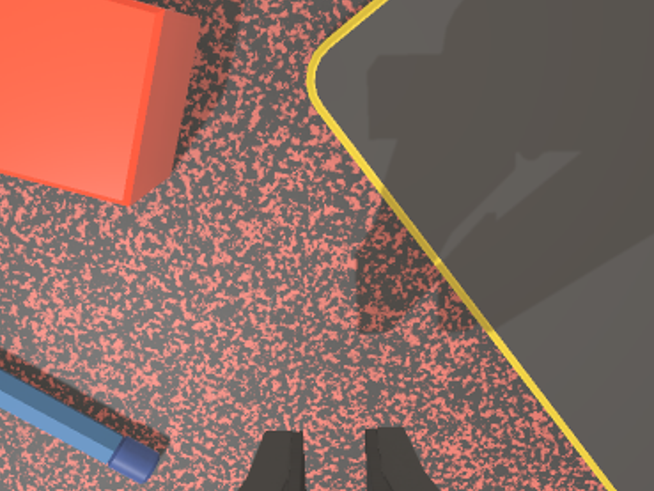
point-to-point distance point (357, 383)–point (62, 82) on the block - 105 mm
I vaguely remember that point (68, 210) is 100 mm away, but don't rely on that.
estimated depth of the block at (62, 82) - 122 mm
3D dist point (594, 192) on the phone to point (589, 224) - 8 mm
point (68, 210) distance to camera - 167 mm
